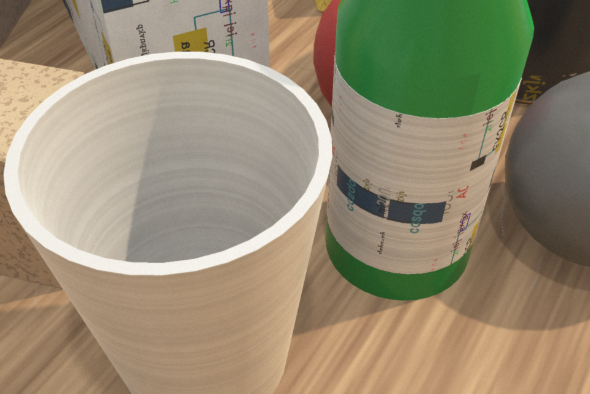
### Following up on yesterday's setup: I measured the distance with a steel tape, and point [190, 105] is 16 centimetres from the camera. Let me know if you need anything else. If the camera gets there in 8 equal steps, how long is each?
2 centimetres

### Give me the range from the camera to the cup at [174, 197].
18 centimetres

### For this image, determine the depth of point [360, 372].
18 centimetres

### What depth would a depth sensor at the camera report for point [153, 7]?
21 centimetres

